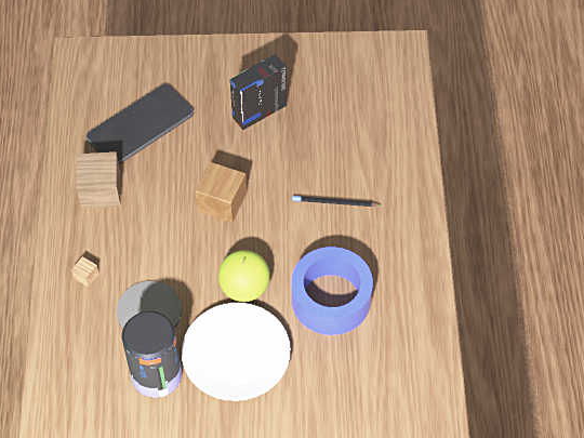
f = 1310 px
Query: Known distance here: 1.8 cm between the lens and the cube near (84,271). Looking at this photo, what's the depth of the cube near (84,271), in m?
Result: That 1.8 cm doesn't fit this picture. I'd estimate 1.77 meters.
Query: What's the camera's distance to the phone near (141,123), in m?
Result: The depth is 1.92 meters.
